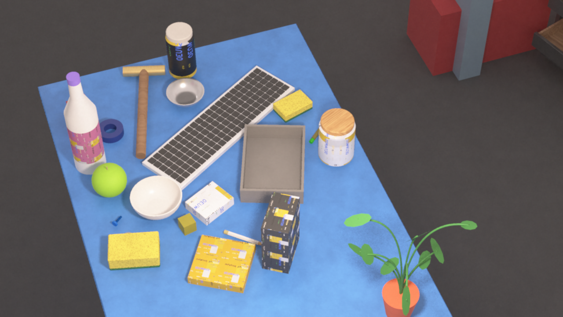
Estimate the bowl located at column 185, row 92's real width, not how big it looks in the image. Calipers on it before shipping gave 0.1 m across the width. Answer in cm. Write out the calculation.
Physical span = 10.0 cm (as stated)
Answer: 10.0 cm
